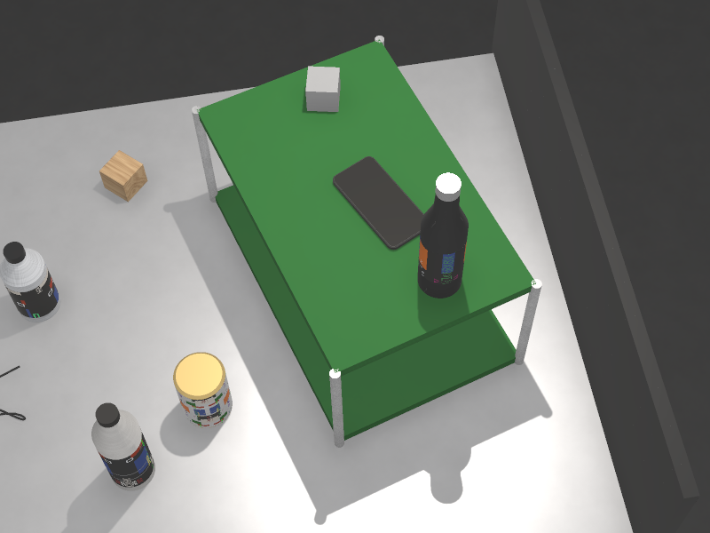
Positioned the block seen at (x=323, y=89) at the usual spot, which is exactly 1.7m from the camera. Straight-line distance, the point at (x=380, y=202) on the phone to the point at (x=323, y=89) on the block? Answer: 0.18m
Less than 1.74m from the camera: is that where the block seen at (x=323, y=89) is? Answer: yes
